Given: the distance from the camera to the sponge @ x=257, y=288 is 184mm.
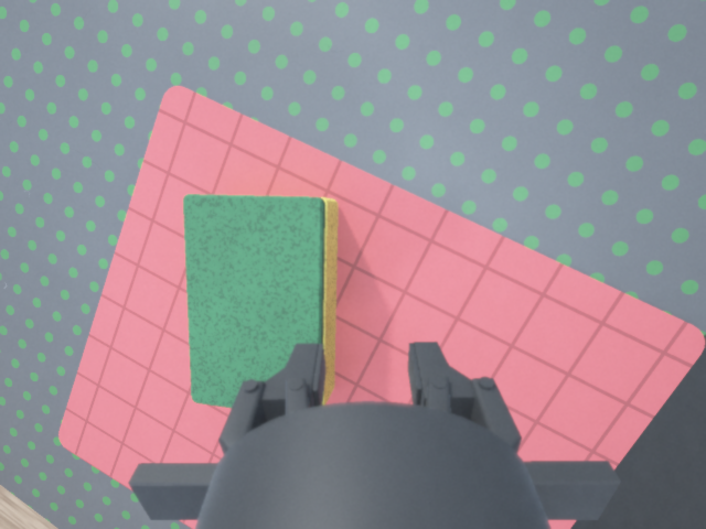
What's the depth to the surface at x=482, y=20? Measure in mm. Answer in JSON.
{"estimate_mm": 179}
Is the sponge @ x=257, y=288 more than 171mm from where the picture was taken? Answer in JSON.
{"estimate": true}
